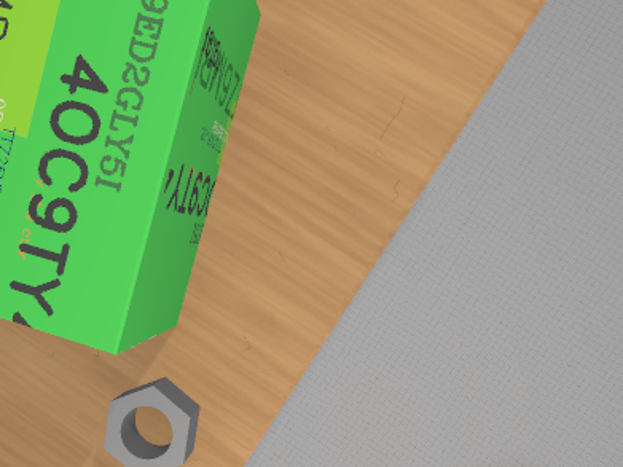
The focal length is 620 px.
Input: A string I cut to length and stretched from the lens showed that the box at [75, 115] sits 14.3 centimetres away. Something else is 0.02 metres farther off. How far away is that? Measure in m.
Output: 0.163 metres
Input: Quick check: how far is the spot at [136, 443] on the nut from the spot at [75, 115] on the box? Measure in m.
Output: 0.106 metres
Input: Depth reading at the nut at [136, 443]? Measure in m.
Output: 0.19 metres
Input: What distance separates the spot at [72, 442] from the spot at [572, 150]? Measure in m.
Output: 1.013 metres
